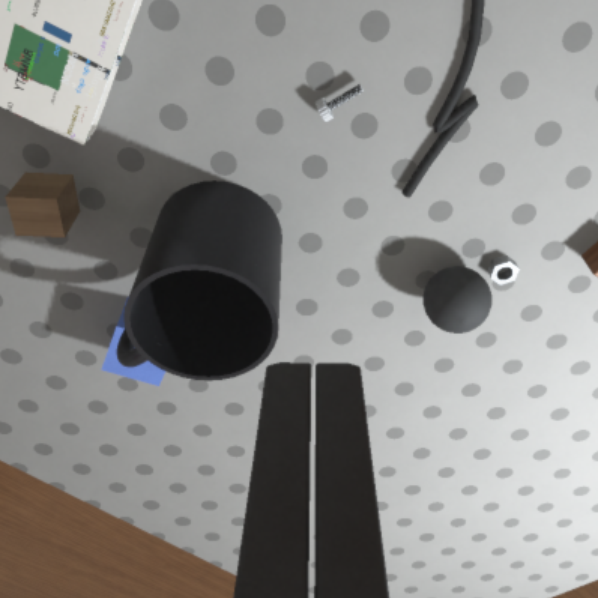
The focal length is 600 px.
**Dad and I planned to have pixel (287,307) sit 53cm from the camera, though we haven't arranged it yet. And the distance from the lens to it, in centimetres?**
41cm

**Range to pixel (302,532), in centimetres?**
7cm

